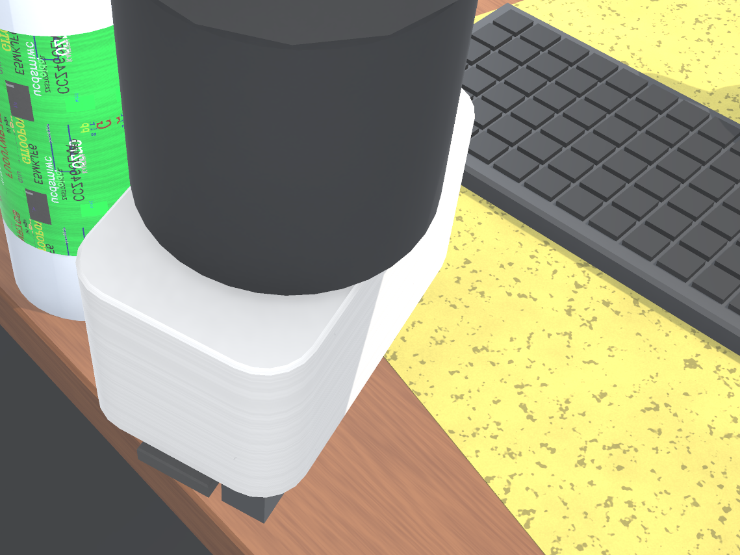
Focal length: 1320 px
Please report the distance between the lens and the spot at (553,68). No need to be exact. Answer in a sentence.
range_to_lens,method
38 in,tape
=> The depth of the spot at (553,68) is 38 in.
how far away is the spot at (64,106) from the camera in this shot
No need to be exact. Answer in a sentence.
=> Relative to the camera, the spot at (64,106) sits at a depth of 27 in.
